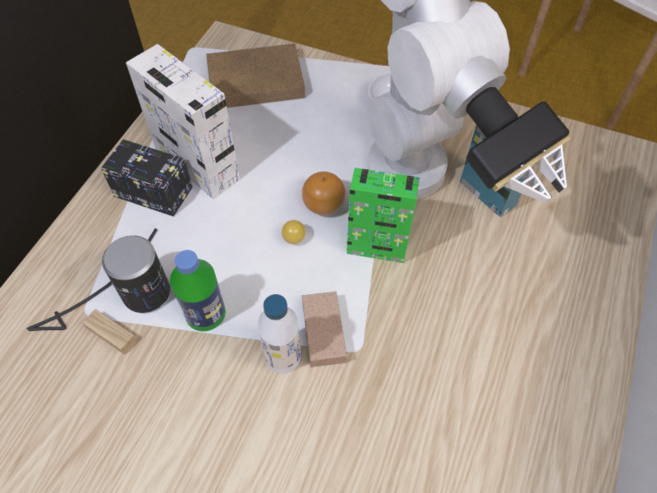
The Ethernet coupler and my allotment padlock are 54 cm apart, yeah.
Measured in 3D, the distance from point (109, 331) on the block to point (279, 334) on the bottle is 28.2 cm.
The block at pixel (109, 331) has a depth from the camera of 90.2 cm.
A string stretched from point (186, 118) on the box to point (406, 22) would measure 34.8 cm.
